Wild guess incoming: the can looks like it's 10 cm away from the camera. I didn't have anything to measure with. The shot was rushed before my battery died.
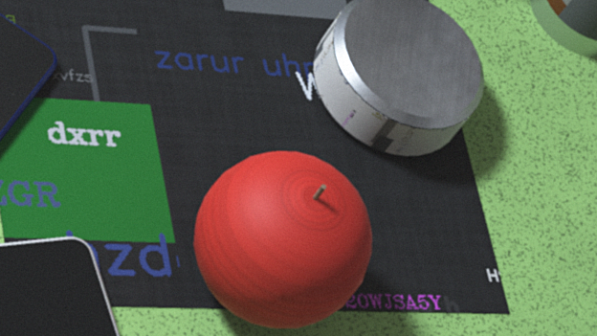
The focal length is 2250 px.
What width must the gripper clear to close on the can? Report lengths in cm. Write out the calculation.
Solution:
Depth ≈ 114.2 cm
Edges: (333, 22), (462, 125)
Apparent size = √((462 - 333)² + (125 - 22)²) = 165 px
True size = depth · apparent size / focal length = 114.2 · 165 / 2250 = 8.4 cm
